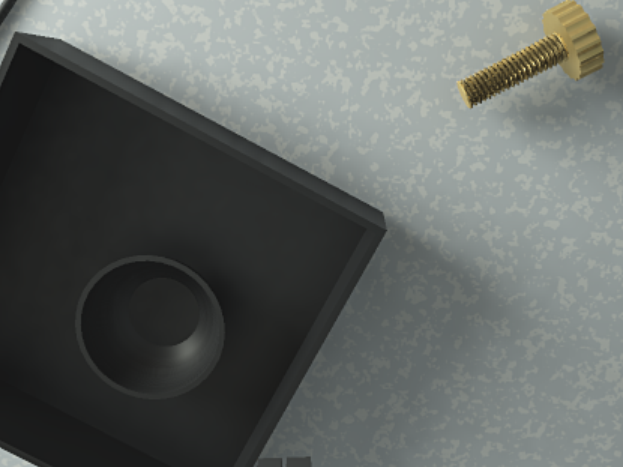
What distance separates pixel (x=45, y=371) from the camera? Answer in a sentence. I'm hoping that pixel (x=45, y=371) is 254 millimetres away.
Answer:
The camera is separated from pixel (x=45, y=371) by 395 millimetres.
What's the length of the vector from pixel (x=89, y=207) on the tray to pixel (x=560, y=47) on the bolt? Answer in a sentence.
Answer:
The 3D distance between pixel (x=89, y=207) on the tray and pixel (x=560, y=47) on the bolt comes to 266 millimetres.
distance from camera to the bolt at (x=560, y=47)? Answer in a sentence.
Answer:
The camera sees the bolt at (x=560, y=47) at a depth of 314 millimetres.
